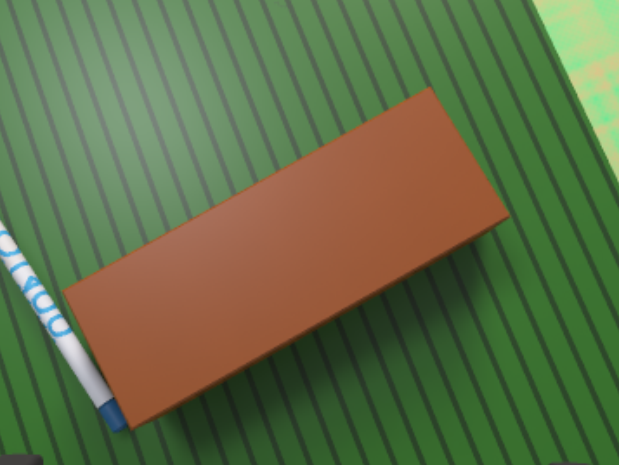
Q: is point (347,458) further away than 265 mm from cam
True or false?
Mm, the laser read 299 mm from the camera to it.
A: true
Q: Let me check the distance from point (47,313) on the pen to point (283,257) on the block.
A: Straight line: 115 mm.
